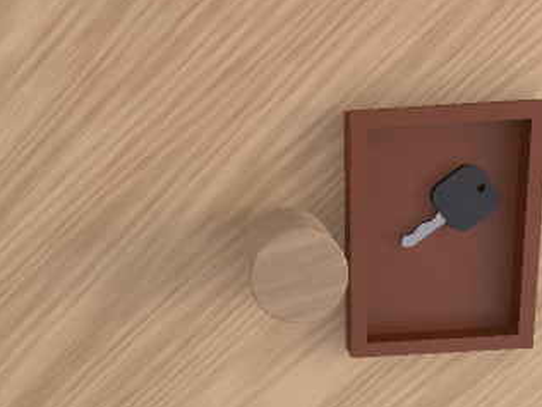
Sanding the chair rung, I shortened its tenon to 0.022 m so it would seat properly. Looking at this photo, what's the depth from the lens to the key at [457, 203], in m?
0.293 m
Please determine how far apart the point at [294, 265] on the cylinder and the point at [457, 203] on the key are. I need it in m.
0.087 m
